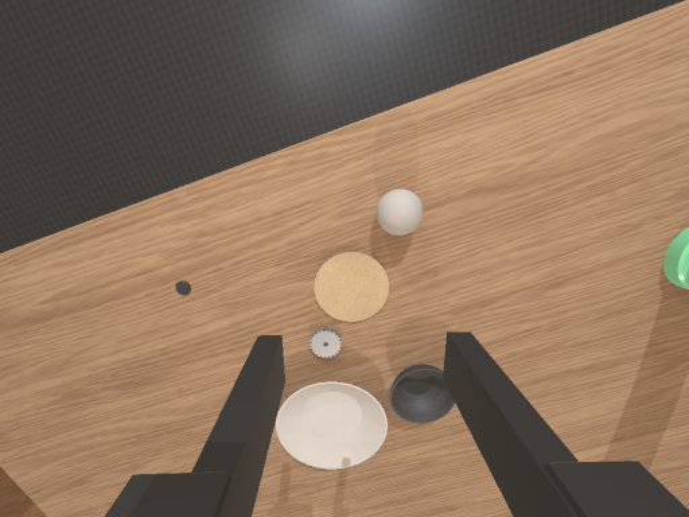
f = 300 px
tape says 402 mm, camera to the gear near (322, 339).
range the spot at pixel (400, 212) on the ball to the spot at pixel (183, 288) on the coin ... 287 mm
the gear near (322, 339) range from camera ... 402 mm
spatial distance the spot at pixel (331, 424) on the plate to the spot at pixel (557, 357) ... 339 mm
